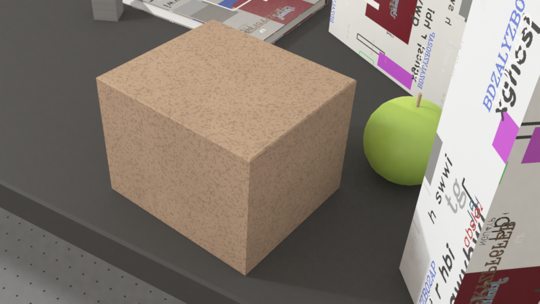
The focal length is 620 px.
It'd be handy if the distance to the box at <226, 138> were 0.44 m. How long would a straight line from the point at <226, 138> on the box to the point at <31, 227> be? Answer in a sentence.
The 3D distance between the point at <226, 138> on the box and the point at <31, 227> comes to 1.075 m.
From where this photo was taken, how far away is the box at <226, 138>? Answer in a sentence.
Seen from the camera, the box at <226, 138> lies at a depth of 0.328 m.
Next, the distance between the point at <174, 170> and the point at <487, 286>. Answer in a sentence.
Between the point at <174, 170> and the point at <487, 286>, the distance is 0.181 m.
